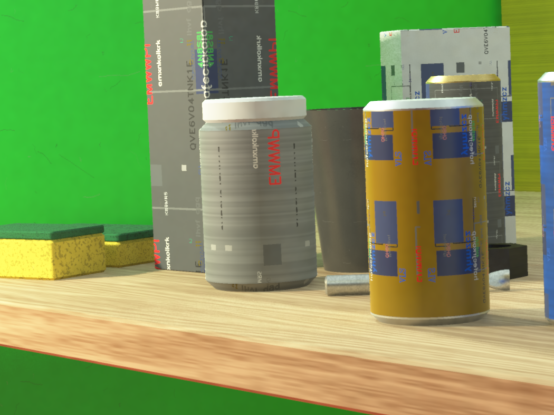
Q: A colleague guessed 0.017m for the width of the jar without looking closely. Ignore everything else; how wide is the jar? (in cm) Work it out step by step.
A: Distance from the camera ≈ 115.6 cm
Opposite edges: (202, 196), (313, 192)
Apparent span = √((313 - 202)² + (196 - 192)²) = 111 px
Focal length ≈ 1770 px
Physical span = distance from the camera × apparent span / focal length = 115.6 × 111 / 1770 = 7.2 cm
